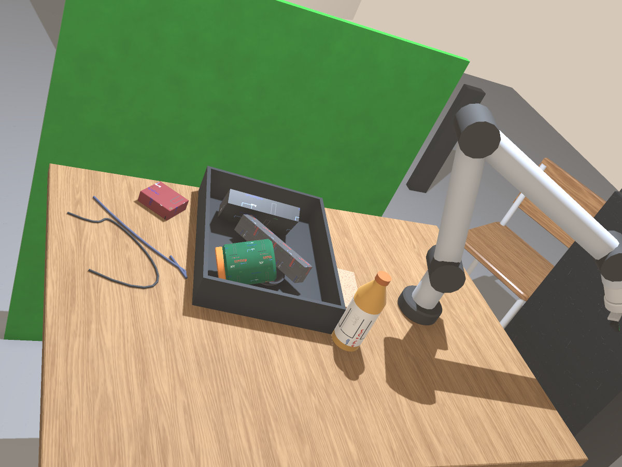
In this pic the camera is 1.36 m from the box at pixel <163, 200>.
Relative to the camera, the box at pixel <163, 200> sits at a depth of 1.36 m.
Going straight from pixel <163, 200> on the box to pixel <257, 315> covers 0.34 m.
